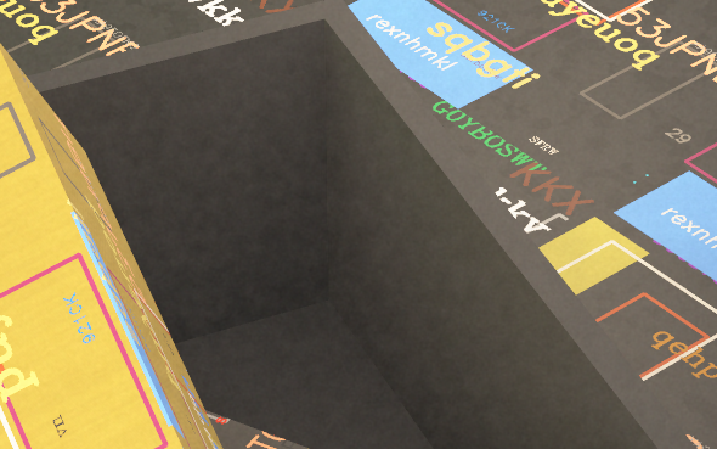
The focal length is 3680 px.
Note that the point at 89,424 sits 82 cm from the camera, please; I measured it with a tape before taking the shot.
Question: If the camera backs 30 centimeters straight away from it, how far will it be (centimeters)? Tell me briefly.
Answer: That comes to 112 centimeters.

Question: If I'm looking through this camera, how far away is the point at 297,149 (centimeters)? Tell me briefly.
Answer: 101.9 centimeters from the camera.

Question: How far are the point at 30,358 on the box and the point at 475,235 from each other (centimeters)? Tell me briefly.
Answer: 14.8 centimeters

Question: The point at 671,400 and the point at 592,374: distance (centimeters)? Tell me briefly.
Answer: It comes to 14.5 centimeters.

